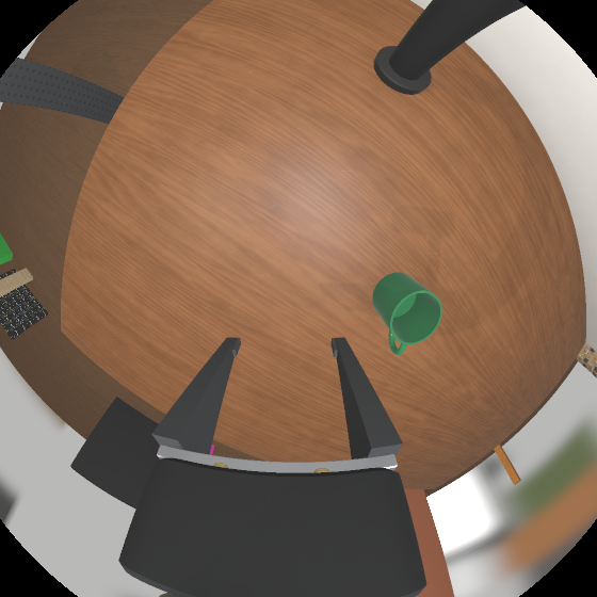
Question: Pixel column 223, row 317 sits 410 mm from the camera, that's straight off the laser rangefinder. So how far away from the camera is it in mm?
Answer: 410

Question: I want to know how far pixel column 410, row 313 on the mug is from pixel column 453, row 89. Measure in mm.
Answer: 461

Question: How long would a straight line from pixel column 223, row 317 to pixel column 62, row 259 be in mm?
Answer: 2088

